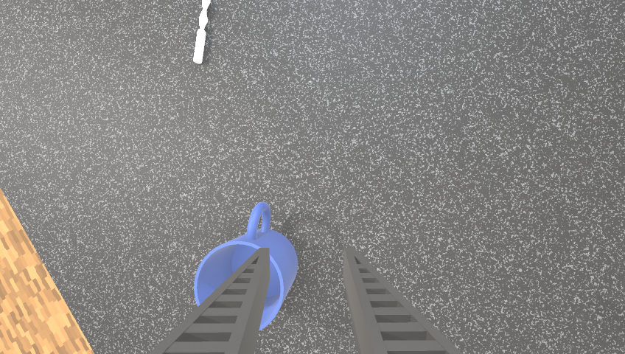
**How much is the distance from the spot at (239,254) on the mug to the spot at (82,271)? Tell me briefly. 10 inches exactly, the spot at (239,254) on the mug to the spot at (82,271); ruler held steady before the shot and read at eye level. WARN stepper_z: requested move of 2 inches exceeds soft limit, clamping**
Straight line: 10 inches.

